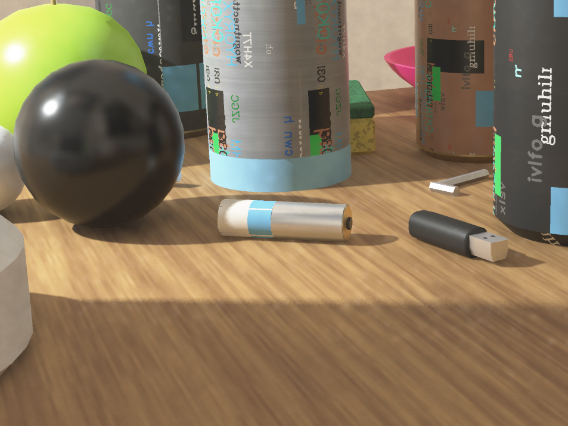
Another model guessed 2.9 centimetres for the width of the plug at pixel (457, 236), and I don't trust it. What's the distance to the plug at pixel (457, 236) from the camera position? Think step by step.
True size ≈ 1.1 cm
Opposite edges: (453, 251), (463, 221)
Size in the image = √((463 − 453)² + (251 − 221)²) = 32 px
Focal length ≈ 1210 px
Depth = focal length × true size ÷ size in the image = 1210 × 1.1 ÷ 32 = 41.6 cm
